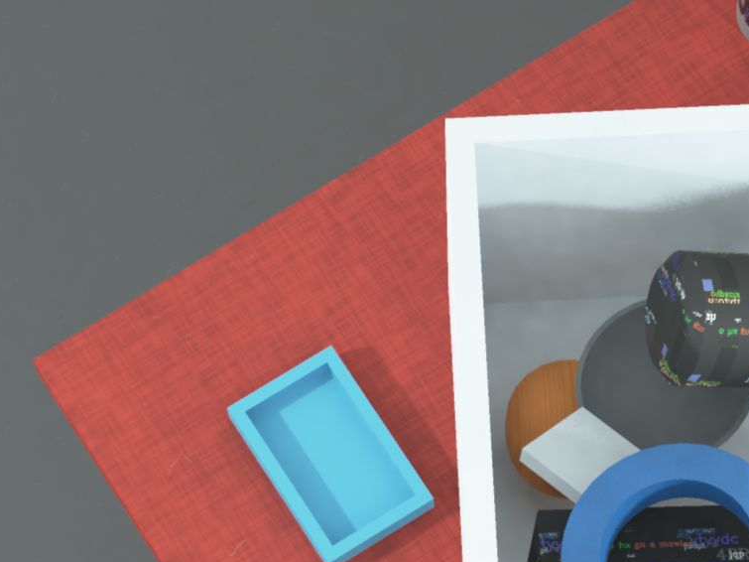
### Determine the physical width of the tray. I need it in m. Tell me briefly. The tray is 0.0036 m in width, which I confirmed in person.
I think there's been a mix-up: it looks like 0.07 m, not 0.0036 m.

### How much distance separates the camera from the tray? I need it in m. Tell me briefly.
About 1.58 m.

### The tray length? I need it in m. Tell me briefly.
Somewhere around 0.11 m.

